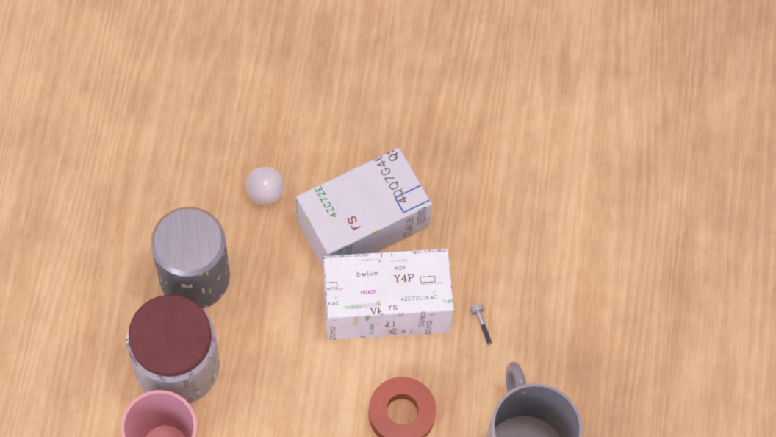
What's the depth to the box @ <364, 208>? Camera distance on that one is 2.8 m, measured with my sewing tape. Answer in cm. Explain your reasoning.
Distance = 280.0 cm (from the question)
There's nothing to calculate: the depth is 280.0 cm.
